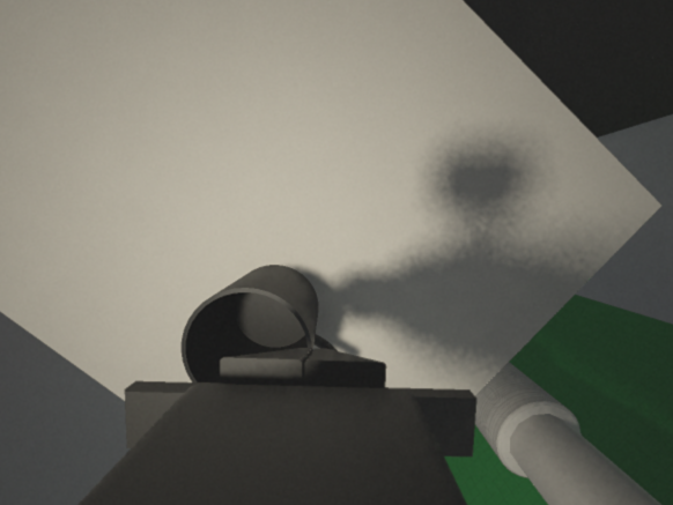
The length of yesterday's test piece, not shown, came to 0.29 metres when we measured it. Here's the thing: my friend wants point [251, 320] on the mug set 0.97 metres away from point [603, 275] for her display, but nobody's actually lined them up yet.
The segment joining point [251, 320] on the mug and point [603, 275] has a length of 1.47 metres.
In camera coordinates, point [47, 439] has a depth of 1.2 metres.
